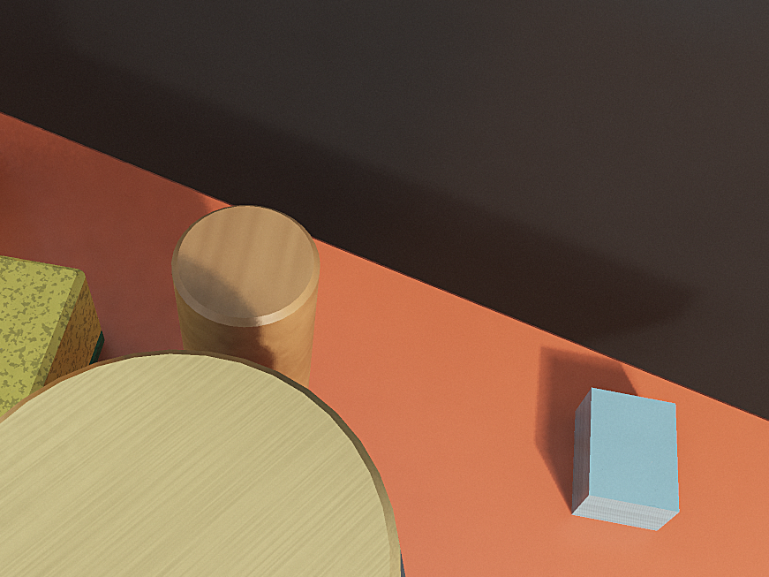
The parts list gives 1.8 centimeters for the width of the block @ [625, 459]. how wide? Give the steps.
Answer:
True span = 1.8 cm (as stated)
So the width is 1.8 cm.
